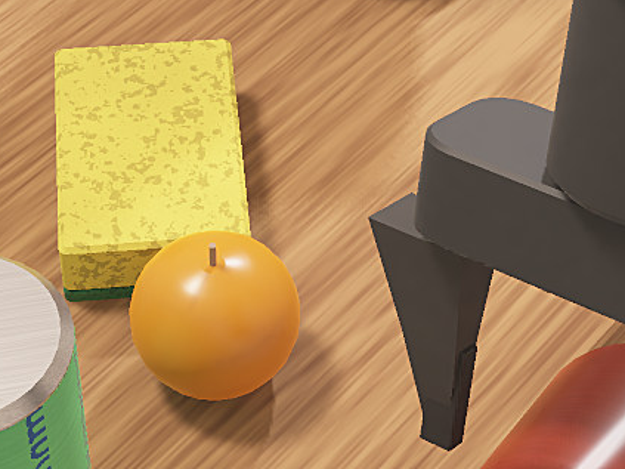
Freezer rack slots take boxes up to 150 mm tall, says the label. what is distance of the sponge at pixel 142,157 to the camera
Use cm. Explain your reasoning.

Physical size ≈ 7.1 cm
Endpoints: (57, 176), (242, 162)
Size in pixels = sqrt((242 - 57)^2 + (176 - 162)^2) = 186 px
Focal length ≈ 2110 px
Depth = focal length * physical size / size in pixels = 2110 * 7.1 / 186 = 80.5 cm
